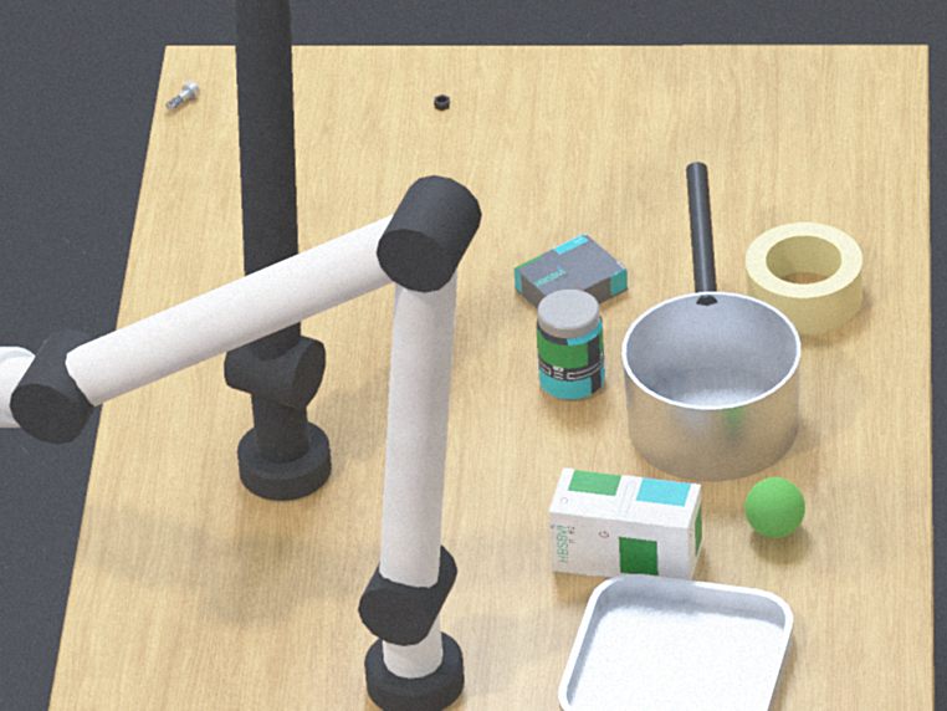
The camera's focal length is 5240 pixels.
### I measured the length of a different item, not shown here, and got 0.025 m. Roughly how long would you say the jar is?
0.11 m

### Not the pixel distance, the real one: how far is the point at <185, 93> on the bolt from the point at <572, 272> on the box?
0.52 m

